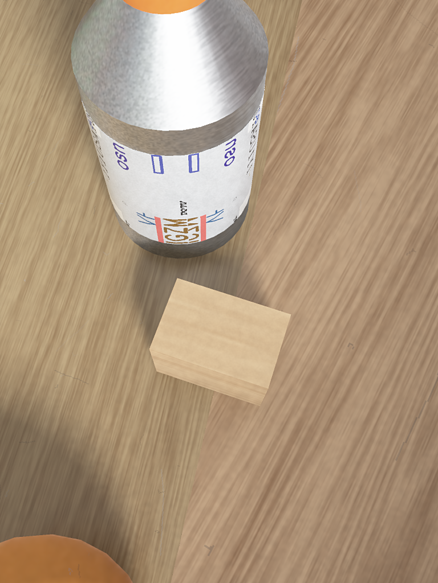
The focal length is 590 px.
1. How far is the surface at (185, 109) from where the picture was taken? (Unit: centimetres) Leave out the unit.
17.7
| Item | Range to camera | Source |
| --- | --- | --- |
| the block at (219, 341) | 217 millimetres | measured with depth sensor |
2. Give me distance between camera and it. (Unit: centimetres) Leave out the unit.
21.7
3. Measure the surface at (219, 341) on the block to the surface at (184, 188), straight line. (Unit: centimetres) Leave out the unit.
5.7
